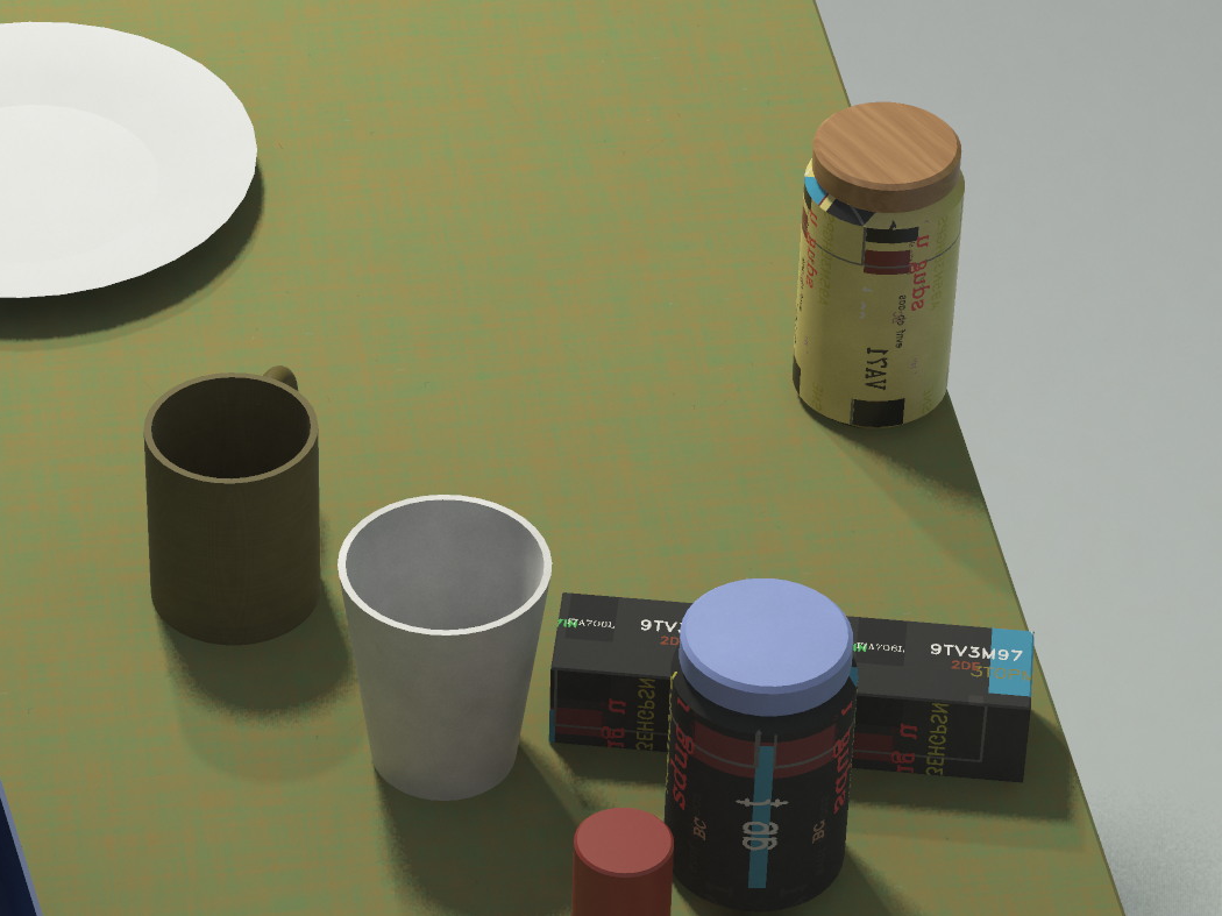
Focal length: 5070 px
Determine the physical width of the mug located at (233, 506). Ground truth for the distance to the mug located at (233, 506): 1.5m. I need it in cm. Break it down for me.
Distance ~ 150.0 cm (as stated)
Edge pixels: (147, 510), (318, 503)
Size in pixels = sqrt((318 - 147)**2 + (510 - 503)**2) = 171 px
True size = distance * size in pixels / focal length = 150.0 * 171 / 5070 = 5.1 cm
